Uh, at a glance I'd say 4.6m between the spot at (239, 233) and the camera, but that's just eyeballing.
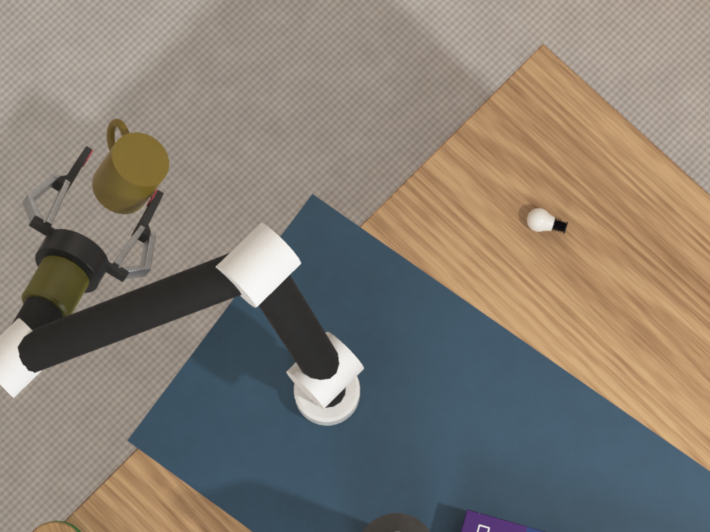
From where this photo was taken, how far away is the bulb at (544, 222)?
The bulb at (544, 222) sits about 2.72m away.
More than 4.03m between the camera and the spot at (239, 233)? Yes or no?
No.
